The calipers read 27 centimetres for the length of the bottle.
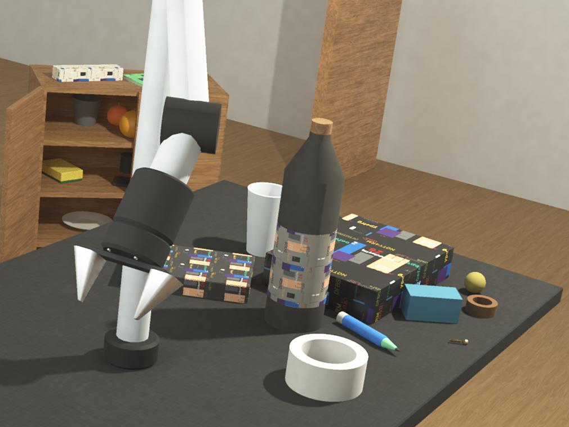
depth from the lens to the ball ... 180 centimetres
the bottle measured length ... 27 centimetres
